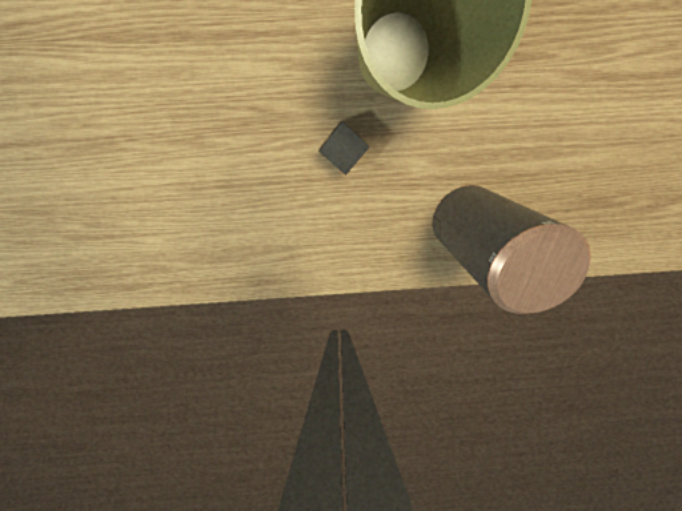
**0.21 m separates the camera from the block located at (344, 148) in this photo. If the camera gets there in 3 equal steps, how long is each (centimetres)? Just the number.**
7

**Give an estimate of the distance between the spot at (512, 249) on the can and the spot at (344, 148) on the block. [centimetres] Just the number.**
12.6

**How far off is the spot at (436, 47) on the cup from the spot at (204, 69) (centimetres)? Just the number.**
15.9

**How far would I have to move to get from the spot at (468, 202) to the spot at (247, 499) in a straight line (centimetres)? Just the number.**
202.1

